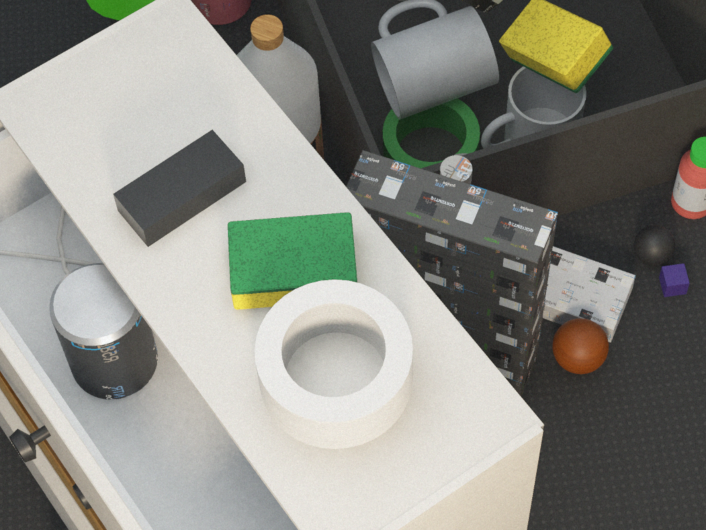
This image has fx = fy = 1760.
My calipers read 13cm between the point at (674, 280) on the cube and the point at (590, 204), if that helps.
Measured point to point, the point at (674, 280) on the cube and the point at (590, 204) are 13cm apart.
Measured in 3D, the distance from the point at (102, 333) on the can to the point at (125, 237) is 8cm.
